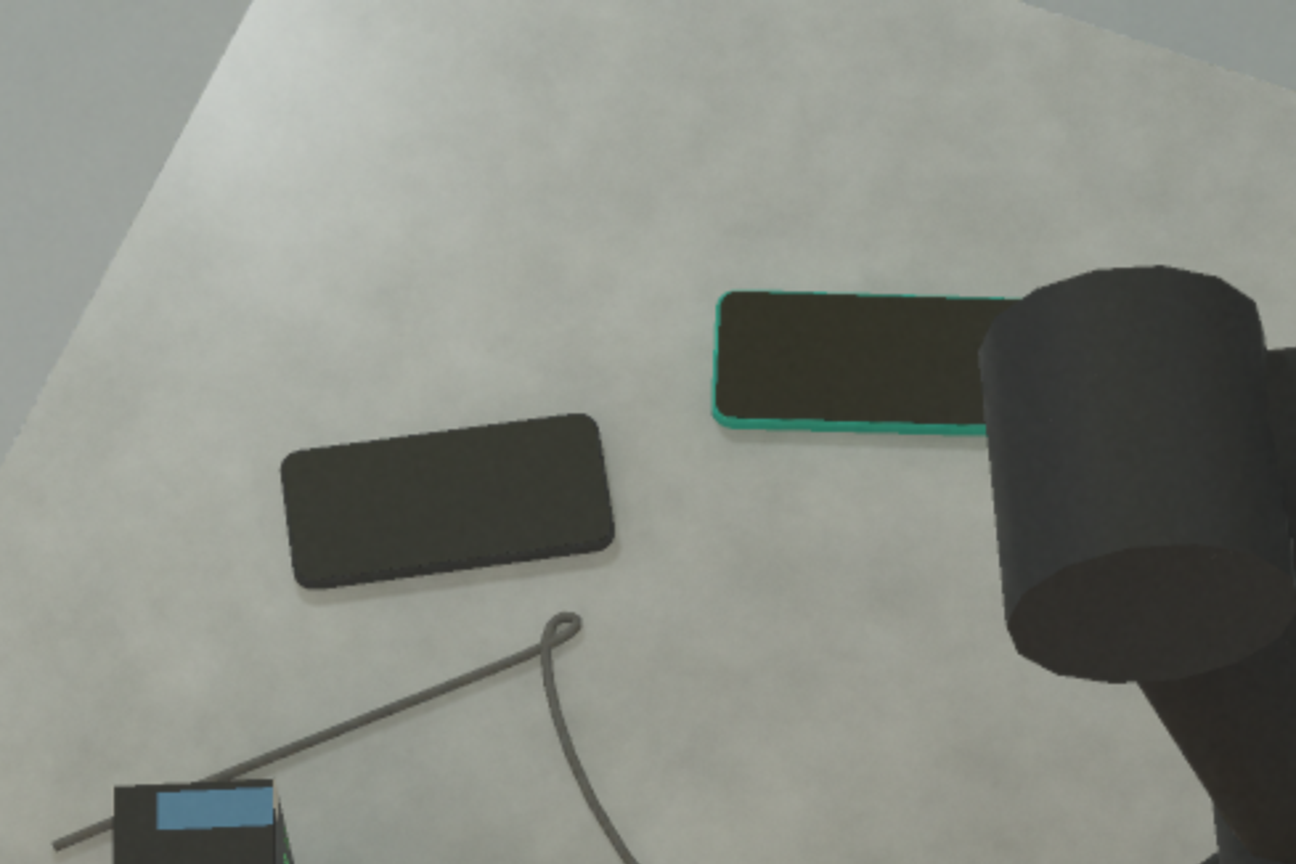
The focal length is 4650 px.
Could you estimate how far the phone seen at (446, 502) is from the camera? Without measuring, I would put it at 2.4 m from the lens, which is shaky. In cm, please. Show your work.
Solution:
Real size ≈ 14.6 cm
Opposite edges: (286, 523), (606, 479)
Apparent size = √((606 − 286)² + (523 − 479)²) = 323 px
Distance = focal length × real size / apparent size = 4650 × 14.6 / 323 = 210.2 cm
